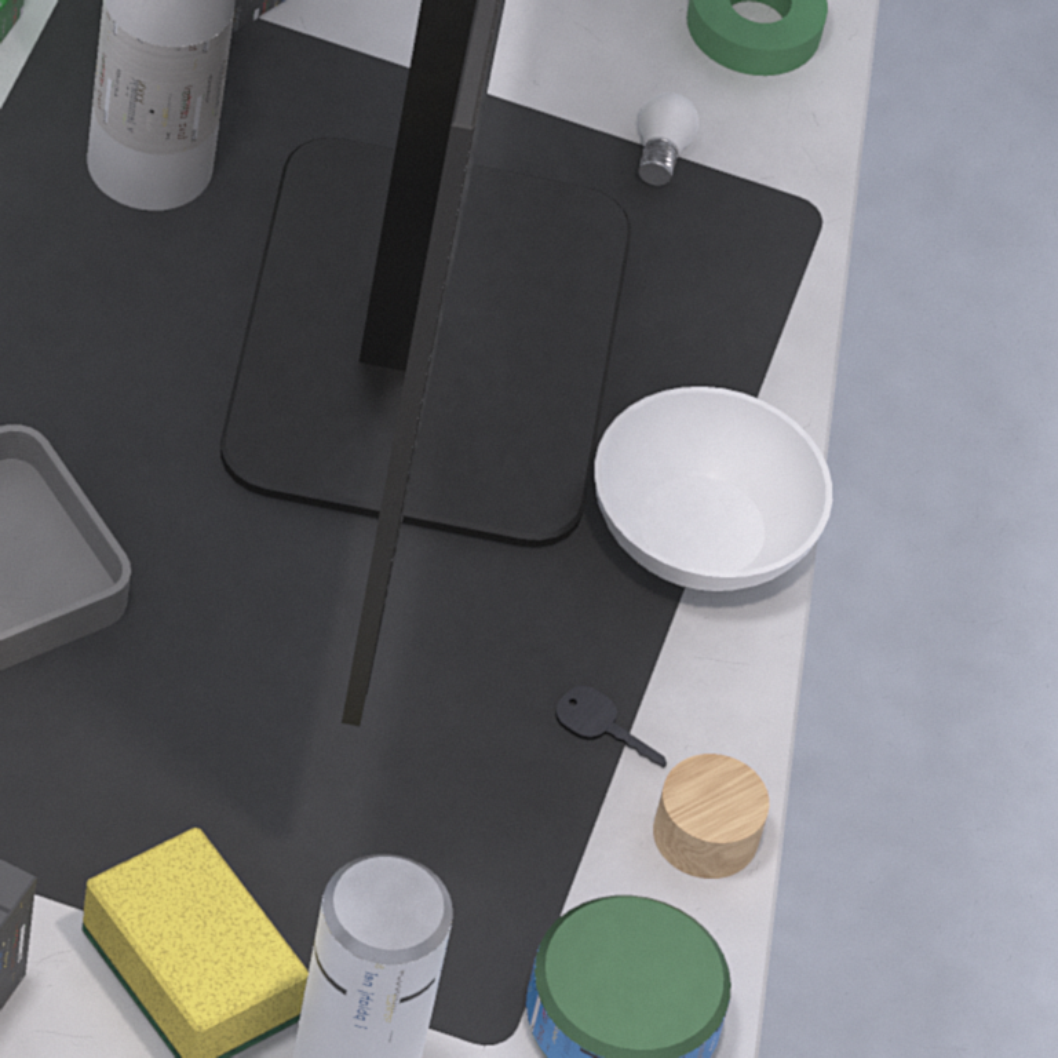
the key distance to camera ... 2.4m
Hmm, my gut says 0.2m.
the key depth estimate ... 2.4m
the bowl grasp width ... 0.1m
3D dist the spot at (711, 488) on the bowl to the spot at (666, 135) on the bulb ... 0.2m
